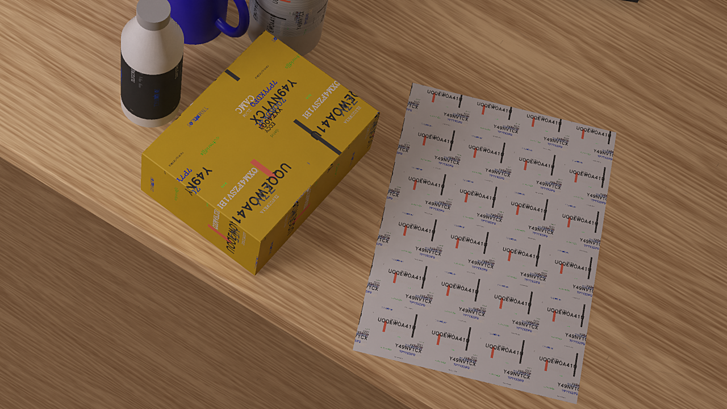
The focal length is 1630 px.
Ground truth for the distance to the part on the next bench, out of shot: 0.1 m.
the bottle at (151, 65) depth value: 1.46 m.
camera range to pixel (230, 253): 1.5 m.
